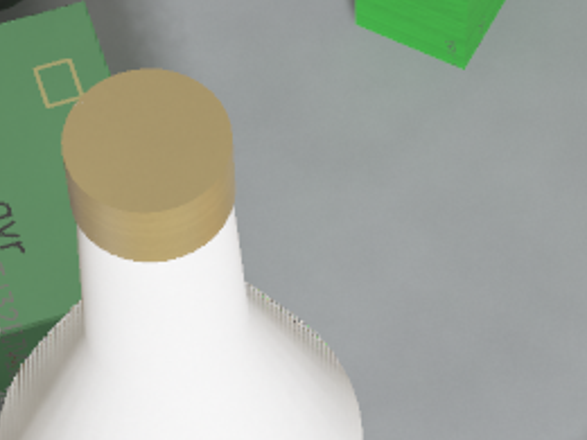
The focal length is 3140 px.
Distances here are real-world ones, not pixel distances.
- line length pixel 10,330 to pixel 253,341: 0.239m
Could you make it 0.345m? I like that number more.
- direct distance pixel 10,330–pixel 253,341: 0.239m
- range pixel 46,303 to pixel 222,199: 0.291m
